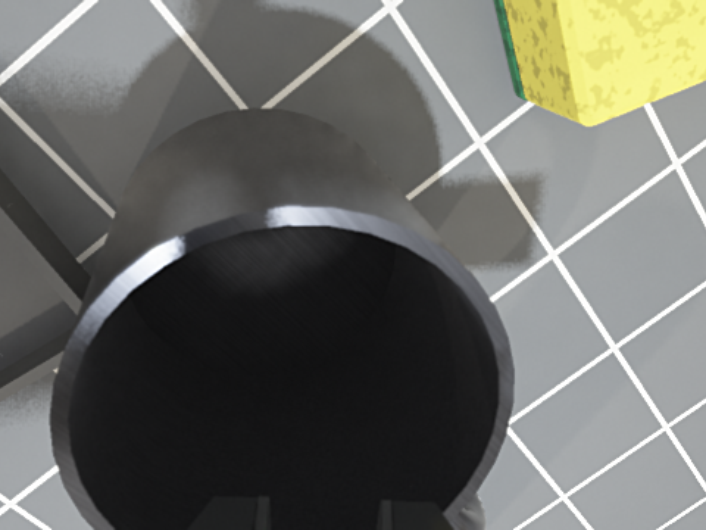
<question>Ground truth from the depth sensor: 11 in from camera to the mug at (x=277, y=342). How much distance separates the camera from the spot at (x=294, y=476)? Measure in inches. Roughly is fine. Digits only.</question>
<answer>9</answer>
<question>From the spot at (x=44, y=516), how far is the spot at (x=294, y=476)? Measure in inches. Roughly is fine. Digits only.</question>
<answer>6</answer>
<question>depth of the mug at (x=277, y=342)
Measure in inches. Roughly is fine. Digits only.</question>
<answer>11</answer>
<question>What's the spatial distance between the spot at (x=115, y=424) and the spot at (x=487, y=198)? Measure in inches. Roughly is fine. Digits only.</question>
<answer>7</answer>
